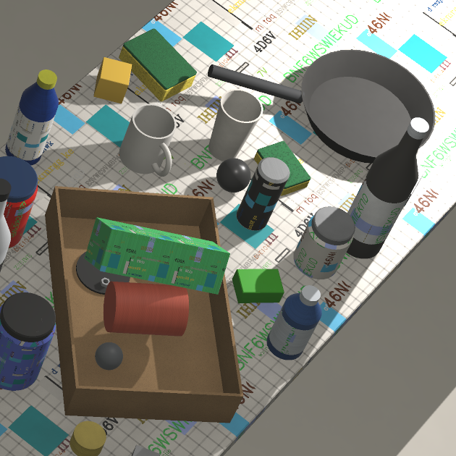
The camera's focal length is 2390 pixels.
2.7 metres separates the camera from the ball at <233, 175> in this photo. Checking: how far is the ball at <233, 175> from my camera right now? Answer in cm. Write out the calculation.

Depth = 270.0 cm (from the question)
No estimate is needed, so the answer is 270.0 cm.
